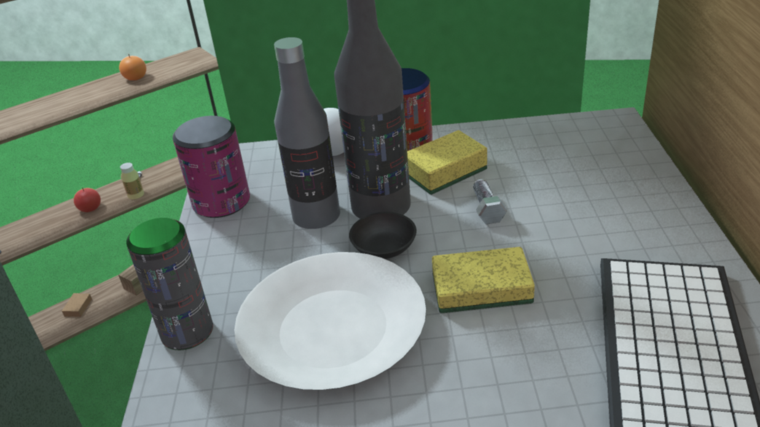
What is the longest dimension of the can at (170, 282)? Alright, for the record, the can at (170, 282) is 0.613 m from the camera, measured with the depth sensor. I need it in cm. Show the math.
Distance from the camera = 61.3 cm, as given
Opposite edges: (149, 219), (192, 347)
Apparent size = sqrt((192 - 149)^2 + (347 - 219)^2) = 135 px
Focal length ≈ 730 px
Actual size = distance from the camera * apparent size / focal length = 61.3 * 135 / 730 = 11.3 cm
